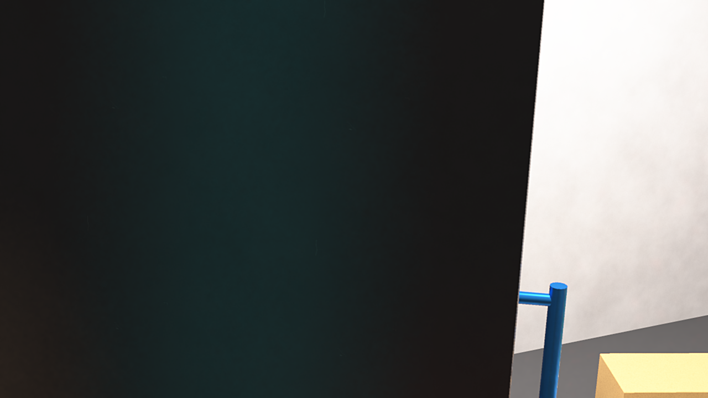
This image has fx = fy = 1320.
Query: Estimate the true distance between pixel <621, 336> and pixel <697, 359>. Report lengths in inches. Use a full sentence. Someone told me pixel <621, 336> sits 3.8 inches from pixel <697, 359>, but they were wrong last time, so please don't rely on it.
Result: Between pixel <621, 336> and pixel <697, 359>, the distance is 8.4 inches.
